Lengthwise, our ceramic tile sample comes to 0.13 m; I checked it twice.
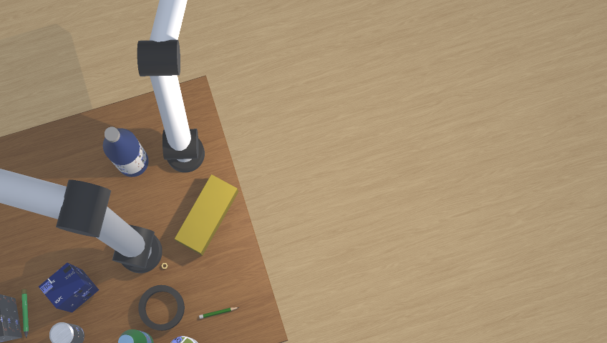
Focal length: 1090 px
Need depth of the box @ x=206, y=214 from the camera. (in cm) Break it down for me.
True size ≈ 7.4 cm
Edge pixels: (193, 207), (221, 222)
Size in pixels = √((221 - 193)² + (222 - 207)²) = 32 px
Distance = focal length × true size / size in pixels = 1090 × 7.4 / 32 = 252.1 cm
